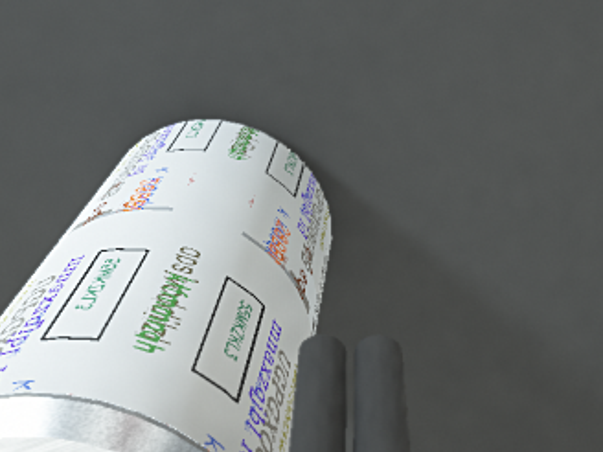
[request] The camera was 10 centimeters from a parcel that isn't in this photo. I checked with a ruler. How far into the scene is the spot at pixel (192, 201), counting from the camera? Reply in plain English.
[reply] The camera sees the spot at pixel (192, 201) at a depth of 18 centimeters.
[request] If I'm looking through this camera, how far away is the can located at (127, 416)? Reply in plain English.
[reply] Measured from the camera, the can located at (127, 416) is 12 centimeters away.
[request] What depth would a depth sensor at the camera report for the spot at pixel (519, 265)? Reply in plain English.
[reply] Seen from the camera, the spot at pixel (519, 265) lies at a depth of 23 centimeters.
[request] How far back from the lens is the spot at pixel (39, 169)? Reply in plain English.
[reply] The scene depth at the spot at pixel (39, 169) is 24 centimeters.
